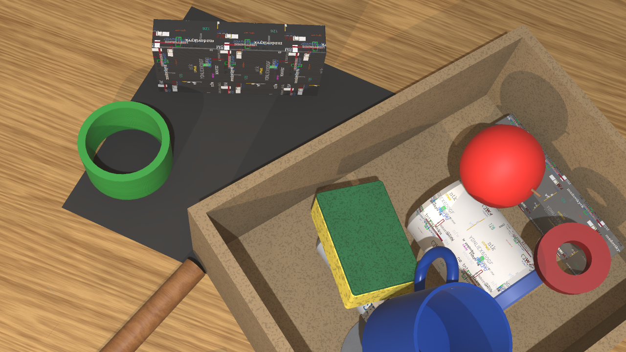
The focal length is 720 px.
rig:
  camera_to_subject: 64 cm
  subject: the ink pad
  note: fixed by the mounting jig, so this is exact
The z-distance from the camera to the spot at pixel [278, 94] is 82.8 cm.
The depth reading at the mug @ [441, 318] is 65.9 cm.
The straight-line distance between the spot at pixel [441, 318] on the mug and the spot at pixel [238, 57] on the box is 33.5 cm.
